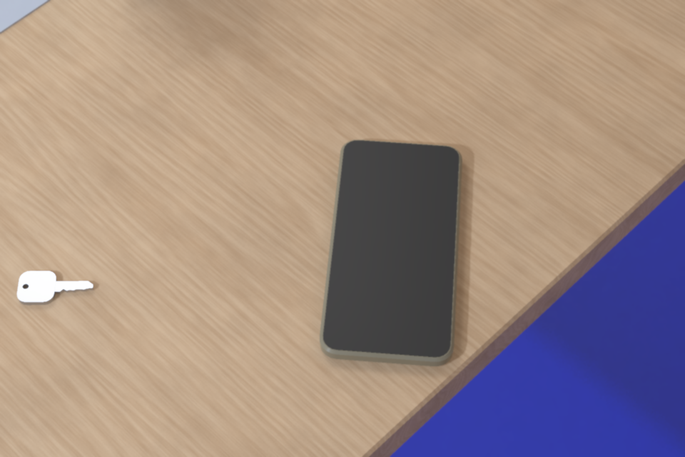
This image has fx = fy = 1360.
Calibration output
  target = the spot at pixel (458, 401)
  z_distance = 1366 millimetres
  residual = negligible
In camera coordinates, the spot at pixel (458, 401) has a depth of 1366 millimetres.
